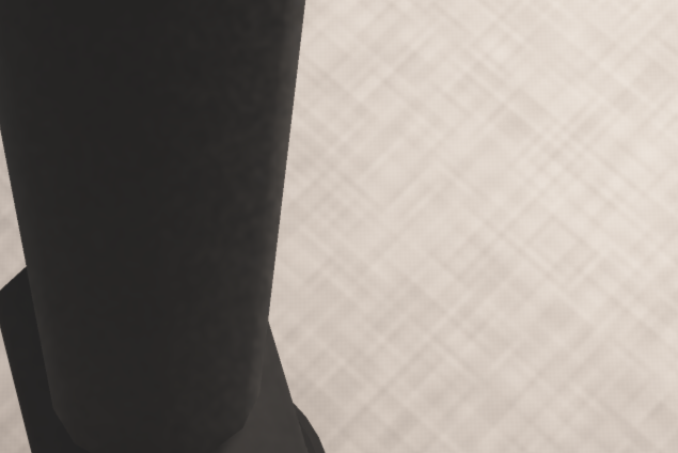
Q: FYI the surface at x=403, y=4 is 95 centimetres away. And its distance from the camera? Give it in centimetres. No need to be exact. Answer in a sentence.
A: That's given as 95 centimetres.
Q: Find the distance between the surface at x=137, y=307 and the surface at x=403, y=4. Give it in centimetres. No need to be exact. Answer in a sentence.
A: It comes to 46 centimetres.
